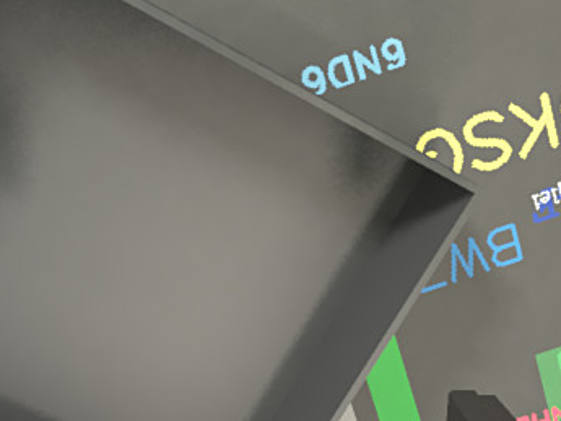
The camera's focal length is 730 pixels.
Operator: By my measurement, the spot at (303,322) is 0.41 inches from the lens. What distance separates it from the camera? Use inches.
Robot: 0.41 inches can't be right. It looks like about 10.7 inches.
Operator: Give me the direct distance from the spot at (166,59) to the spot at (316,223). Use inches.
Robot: Around 3.1 inches.
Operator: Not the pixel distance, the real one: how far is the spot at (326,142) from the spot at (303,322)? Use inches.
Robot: Around 2.7 inches.
